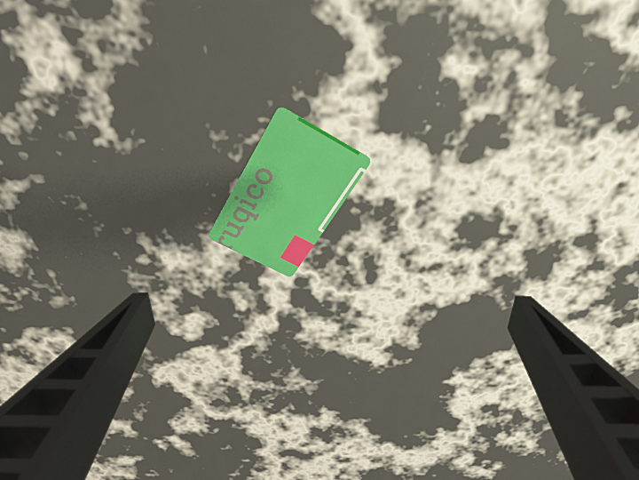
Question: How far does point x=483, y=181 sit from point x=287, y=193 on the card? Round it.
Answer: around 10cm

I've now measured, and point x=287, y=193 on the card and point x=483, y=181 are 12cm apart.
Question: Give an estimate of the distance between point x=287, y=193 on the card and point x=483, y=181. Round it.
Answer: 12cm

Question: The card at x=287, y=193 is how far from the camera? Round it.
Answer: around 29cm

